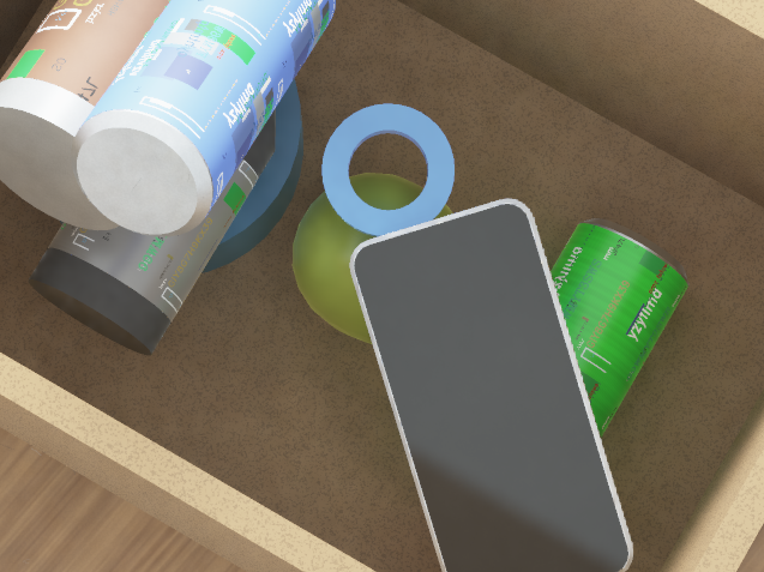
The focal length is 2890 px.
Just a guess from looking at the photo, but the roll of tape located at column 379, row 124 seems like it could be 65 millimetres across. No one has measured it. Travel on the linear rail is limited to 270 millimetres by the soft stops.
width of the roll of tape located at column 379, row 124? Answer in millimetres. I'd put it at 52 millimetres.
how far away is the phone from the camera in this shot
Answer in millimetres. Looks like 1144 millimetres.
